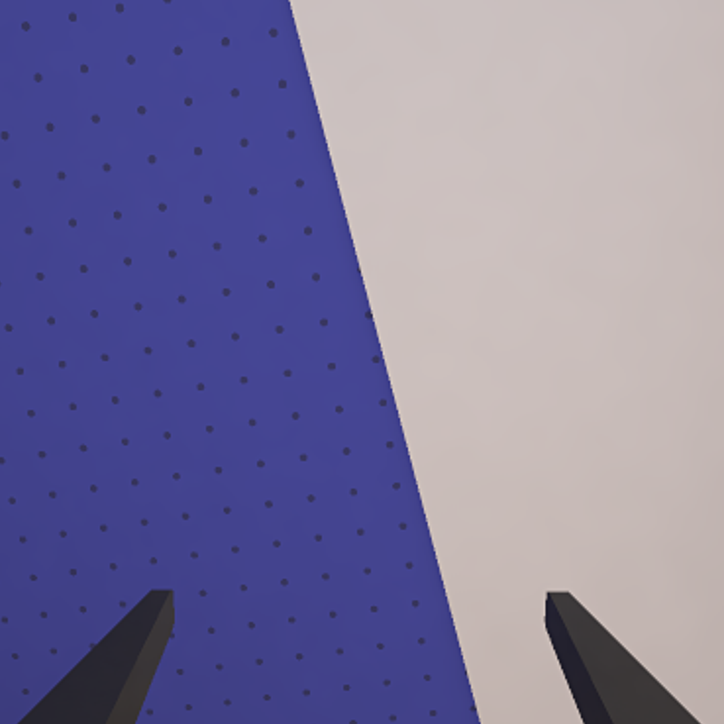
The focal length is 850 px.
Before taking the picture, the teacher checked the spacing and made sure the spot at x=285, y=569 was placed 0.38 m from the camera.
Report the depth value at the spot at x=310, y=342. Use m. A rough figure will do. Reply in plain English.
The depth is 0.36 m.

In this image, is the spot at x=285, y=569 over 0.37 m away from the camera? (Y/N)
Y

